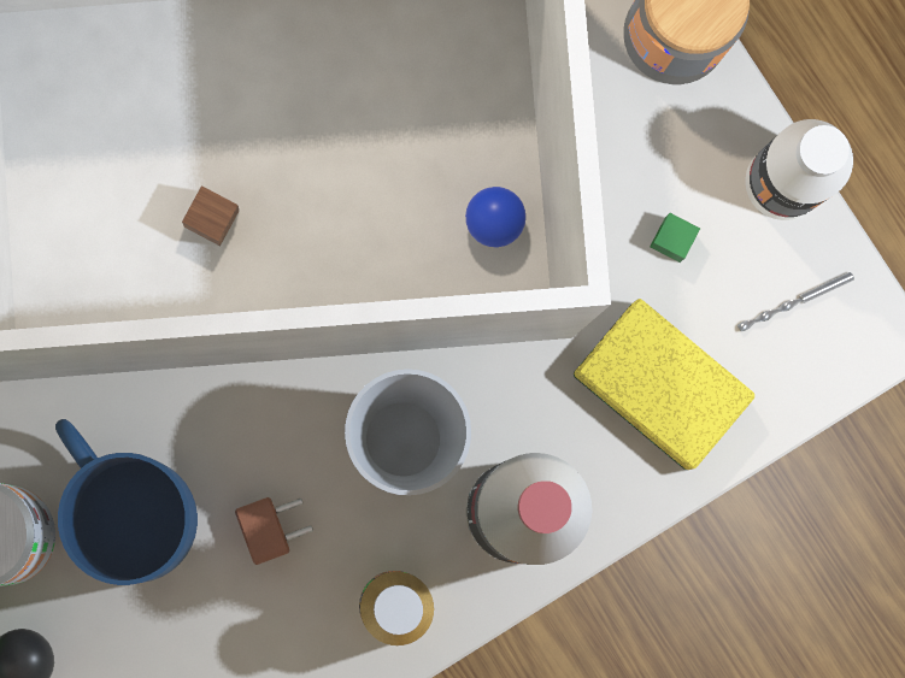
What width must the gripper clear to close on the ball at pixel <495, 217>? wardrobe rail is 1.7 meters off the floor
~0.04 meters.

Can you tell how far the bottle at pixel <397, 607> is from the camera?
~1.45 meters.

